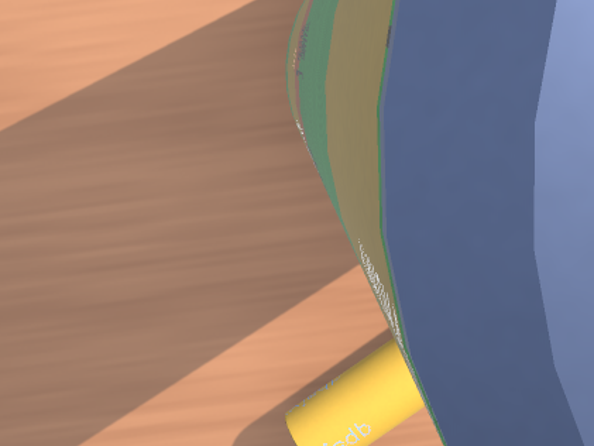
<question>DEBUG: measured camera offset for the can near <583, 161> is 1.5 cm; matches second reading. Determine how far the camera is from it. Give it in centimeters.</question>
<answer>1.5 cm</answer>
